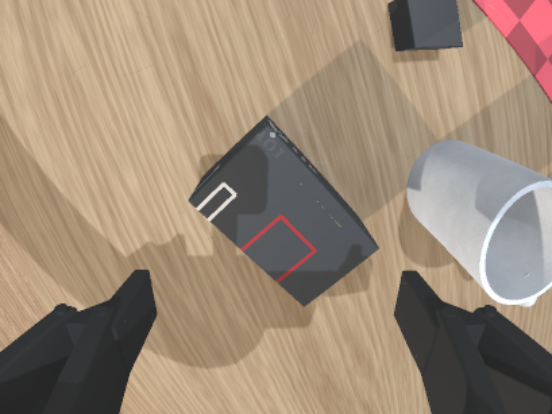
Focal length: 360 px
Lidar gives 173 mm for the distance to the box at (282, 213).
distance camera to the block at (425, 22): 160 mm
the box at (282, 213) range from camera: 173 mm
